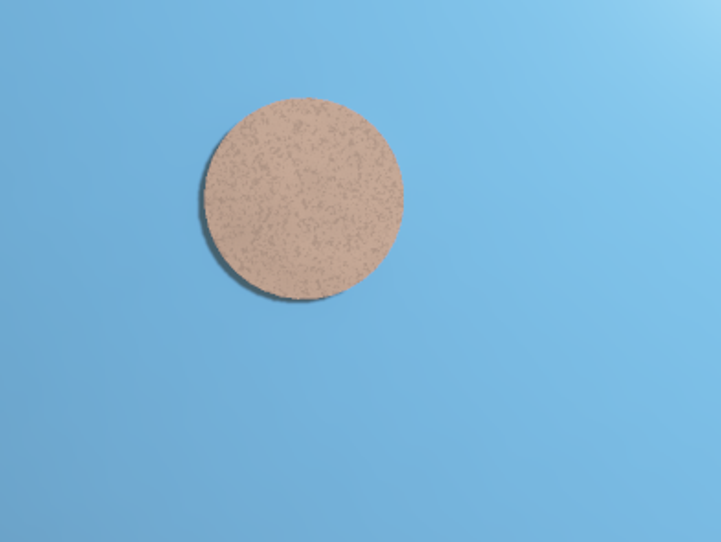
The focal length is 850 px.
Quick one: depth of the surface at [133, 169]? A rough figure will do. 17 inches
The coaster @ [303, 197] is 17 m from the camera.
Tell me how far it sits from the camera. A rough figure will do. Roughly 17 inches. The 17 m figure must have the wrong number or unit.
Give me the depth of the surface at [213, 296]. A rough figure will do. 17 inches
